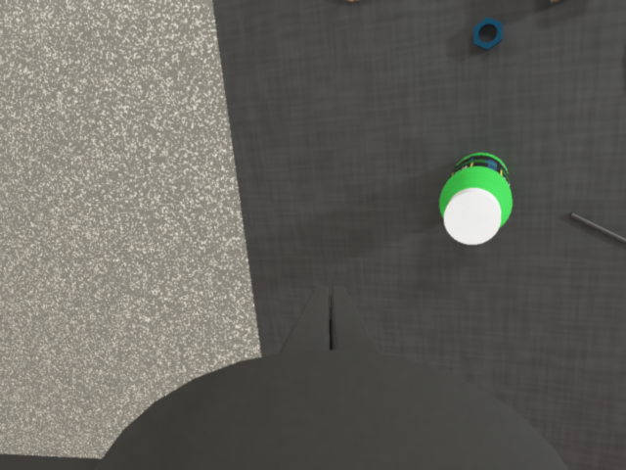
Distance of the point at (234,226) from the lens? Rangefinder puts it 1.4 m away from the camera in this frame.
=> 1.4 m
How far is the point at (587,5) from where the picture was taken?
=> 0.318 m
